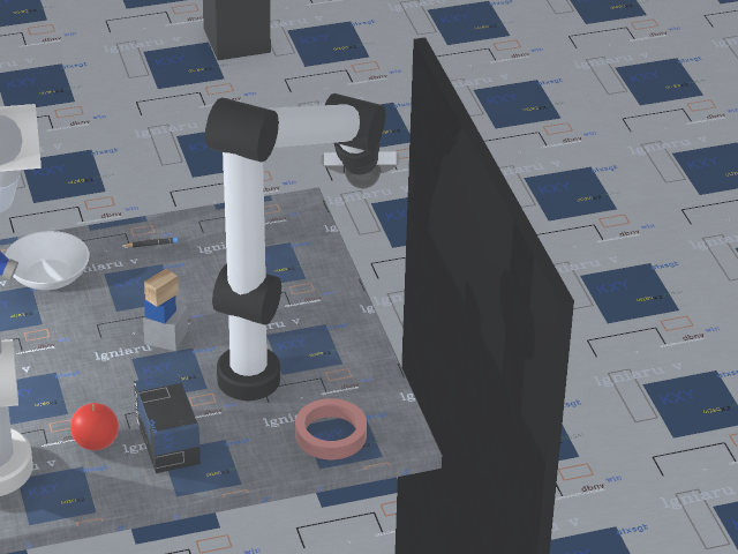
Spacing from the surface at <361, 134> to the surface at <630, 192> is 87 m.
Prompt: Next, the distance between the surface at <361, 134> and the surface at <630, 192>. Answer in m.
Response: 87 m can't be right. It looks like about 2.04 m.

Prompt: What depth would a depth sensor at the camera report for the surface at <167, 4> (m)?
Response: Approximately 5.88 m.

